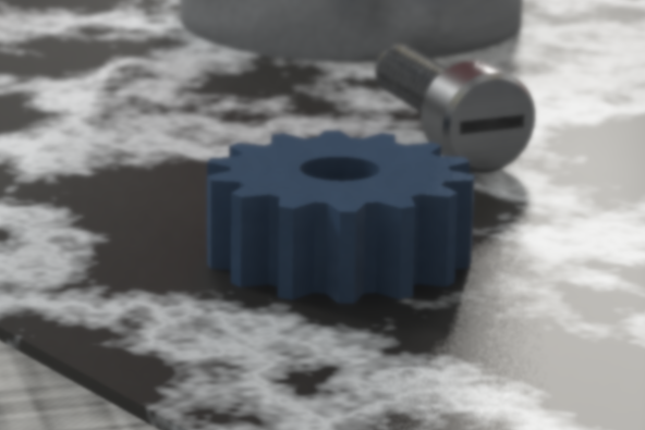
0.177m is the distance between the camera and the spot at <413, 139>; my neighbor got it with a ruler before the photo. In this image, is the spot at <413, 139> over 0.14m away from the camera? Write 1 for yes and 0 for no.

1

